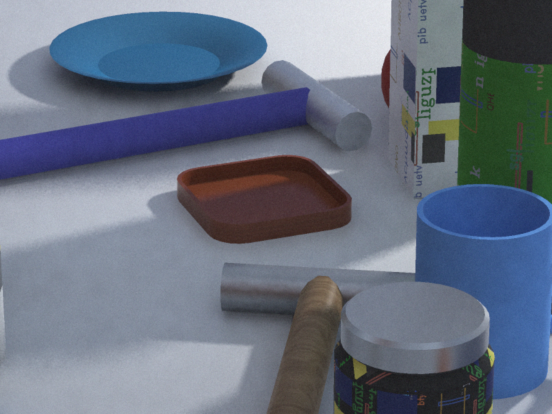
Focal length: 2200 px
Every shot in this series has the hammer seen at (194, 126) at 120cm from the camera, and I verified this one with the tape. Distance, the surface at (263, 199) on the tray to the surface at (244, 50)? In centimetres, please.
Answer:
Straight line: 21 centimetres.
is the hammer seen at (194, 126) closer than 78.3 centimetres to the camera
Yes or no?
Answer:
No.
